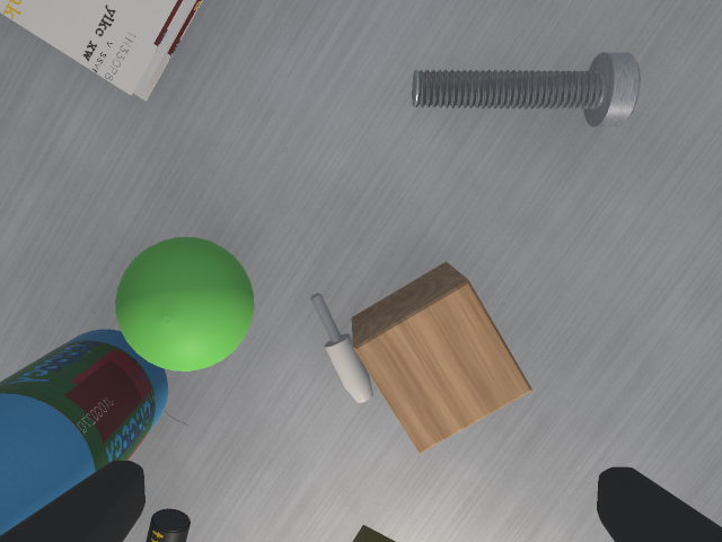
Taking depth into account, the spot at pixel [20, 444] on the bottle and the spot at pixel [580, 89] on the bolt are 18.3 cm apart.
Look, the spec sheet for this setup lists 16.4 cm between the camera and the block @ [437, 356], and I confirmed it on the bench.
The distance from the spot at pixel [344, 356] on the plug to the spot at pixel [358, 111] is 7.9 cm.
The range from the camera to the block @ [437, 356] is 16.4 cm.
